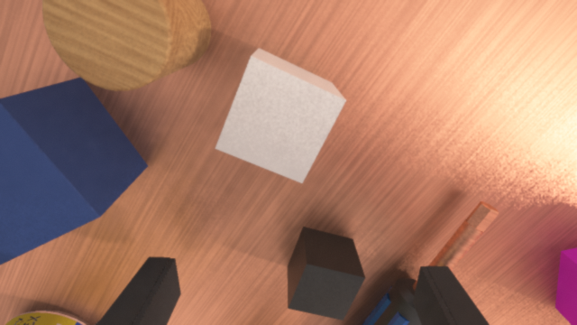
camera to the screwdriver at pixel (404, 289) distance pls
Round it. 15 cm
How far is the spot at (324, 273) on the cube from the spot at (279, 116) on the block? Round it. 7 cm
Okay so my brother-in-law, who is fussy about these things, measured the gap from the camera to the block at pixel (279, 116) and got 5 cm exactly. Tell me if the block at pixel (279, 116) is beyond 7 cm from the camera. no
